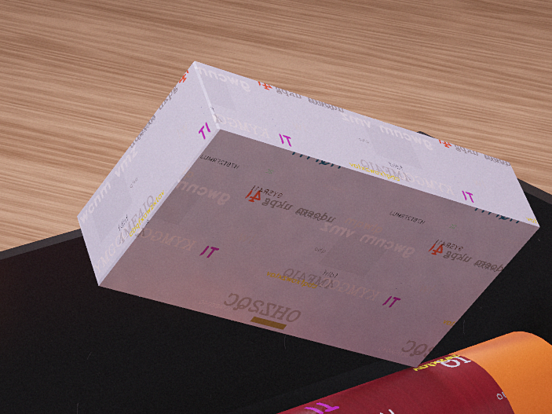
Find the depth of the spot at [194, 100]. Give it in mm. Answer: 1103
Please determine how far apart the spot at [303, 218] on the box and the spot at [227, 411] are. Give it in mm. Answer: 231
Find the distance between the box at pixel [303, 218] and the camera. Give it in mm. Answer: 1136
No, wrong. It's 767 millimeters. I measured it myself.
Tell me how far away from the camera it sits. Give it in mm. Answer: 767
